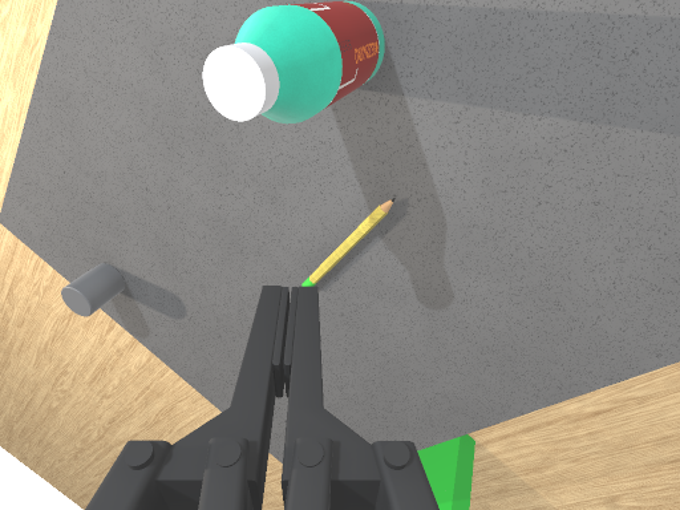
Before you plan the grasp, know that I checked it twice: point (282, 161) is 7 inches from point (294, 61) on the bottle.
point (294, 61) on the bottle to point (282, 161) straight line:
7 inches
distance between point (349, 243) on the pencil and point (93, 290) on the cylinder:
13 inches
